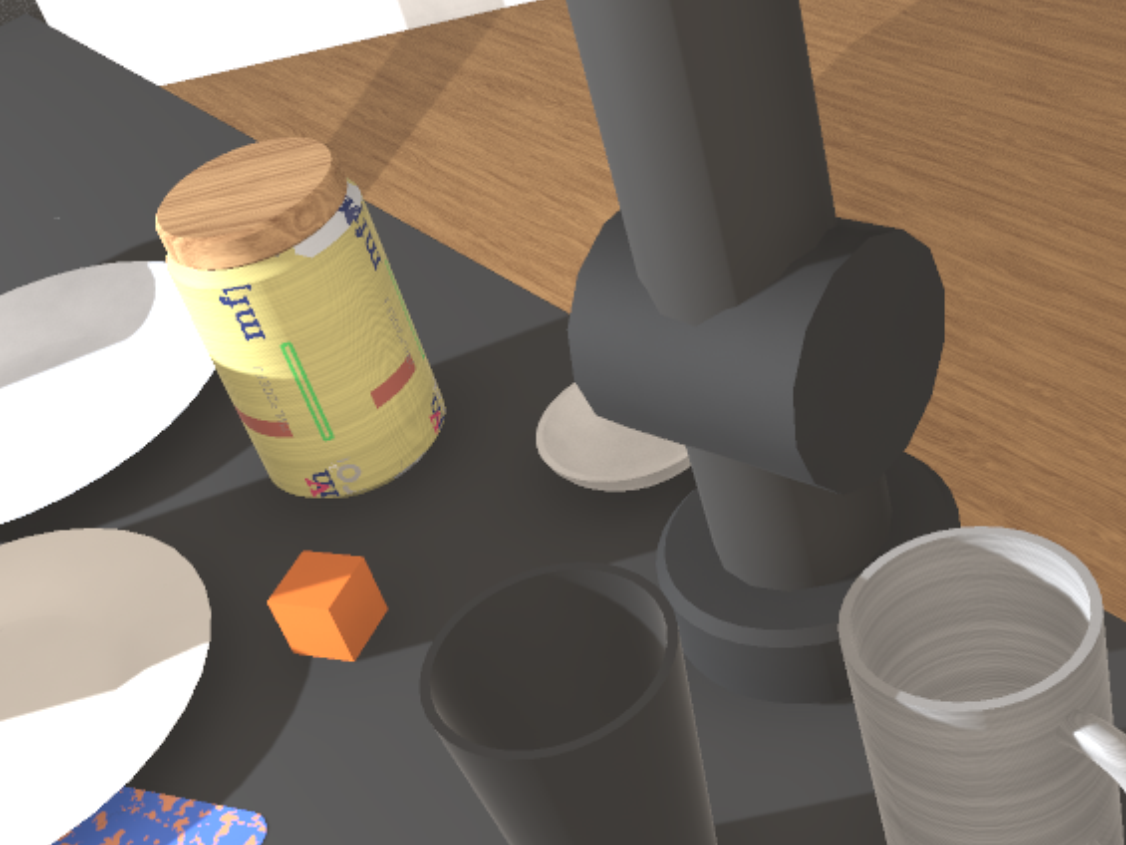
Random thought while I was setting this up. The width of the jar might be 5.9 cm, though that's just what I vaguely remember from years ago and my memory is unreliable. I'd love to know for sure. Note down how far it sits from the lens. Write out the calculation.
Actual span ≈ 8.1 cm
Edges: (213, 363), (392, 275)
Span in the image = √((392 − 213)² + (363 − 275)²) = 199 px
Focal length ≈ 1660 px
Distance from the camera = focal length × actual span / span in the image = 1660 × 8.1 / 199 = 67.6 cm
